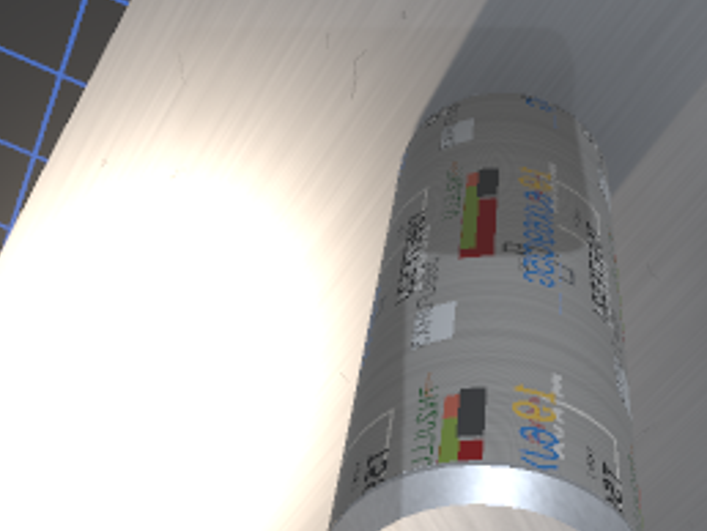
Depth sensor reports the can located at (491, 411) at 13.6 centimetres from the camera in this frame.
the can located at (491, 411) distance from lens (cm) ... 13.6
